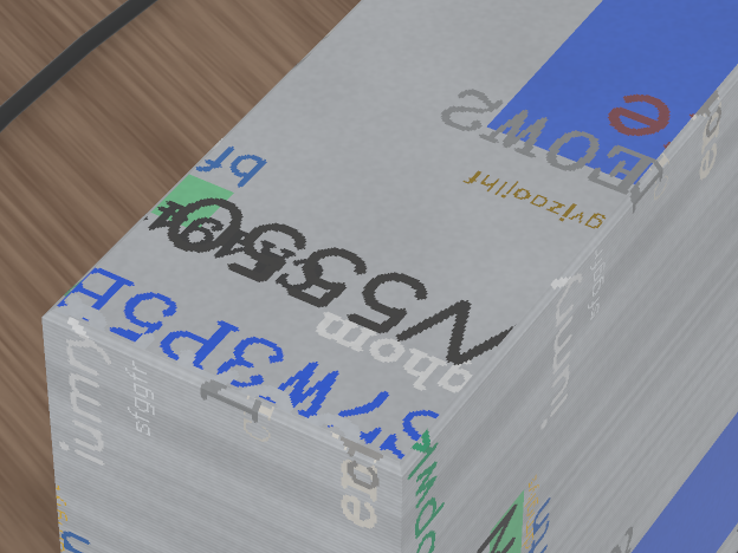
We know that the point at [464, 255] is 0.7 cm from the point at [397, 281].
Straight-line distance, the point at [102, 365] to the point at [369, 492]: 2.8 cm.
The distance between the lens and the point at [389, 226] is 30.6 cm.
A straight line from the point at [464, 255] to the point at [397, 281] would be 0.7 cm long.
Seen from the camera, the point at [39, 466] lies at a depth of 50.7 cm.
